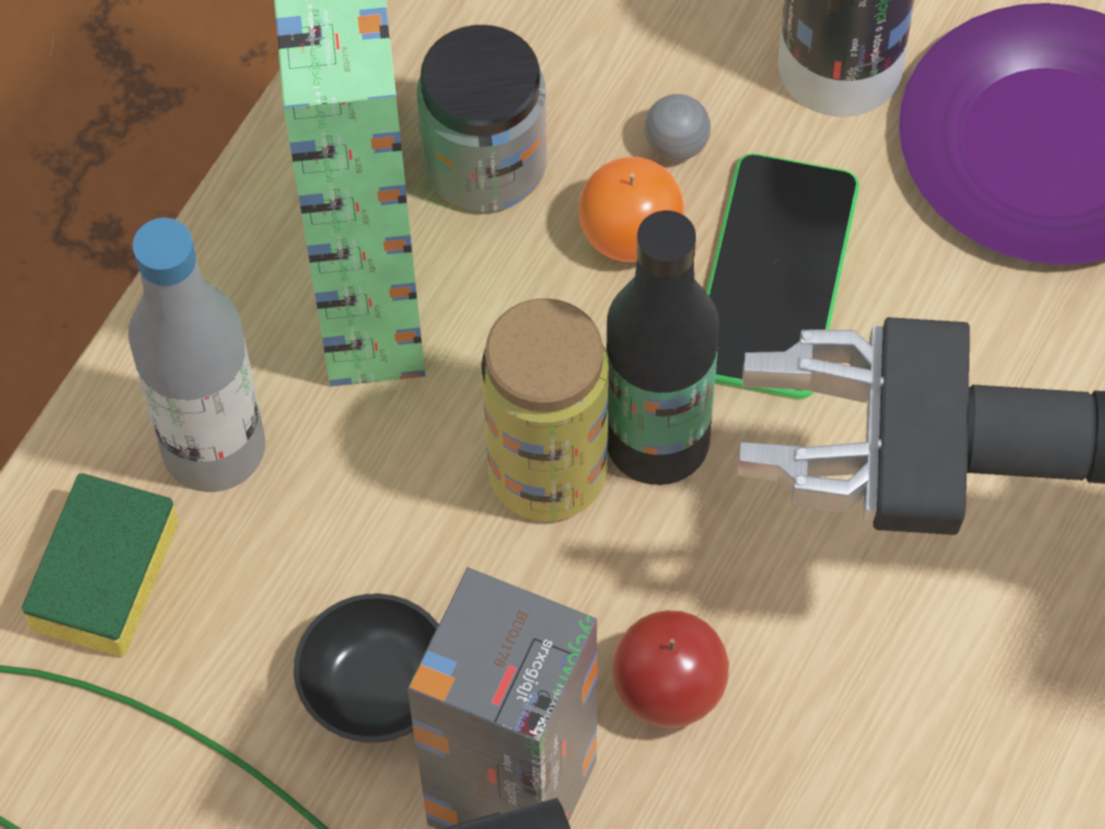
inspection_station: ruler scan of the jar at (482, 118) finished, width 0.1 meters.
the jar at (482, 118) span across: 0.1 meters
